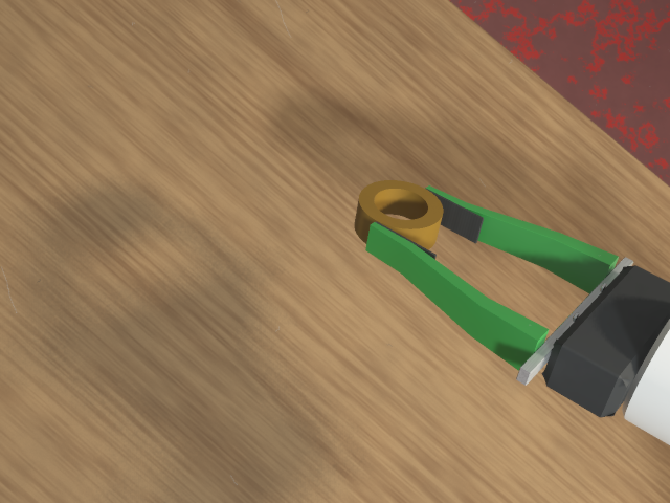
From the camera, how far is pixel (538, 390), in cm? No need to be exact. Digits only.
70
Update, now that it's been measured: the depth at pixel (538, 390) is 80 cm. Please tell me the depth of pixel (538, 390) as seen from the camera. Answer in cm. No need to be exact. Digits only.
80
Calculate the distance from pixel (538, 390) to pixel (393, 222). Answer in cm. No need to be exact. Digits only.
31
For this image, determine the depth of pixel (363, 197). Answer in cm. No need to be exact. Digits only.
59
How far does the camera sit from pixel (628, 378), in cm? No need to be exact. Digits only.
48
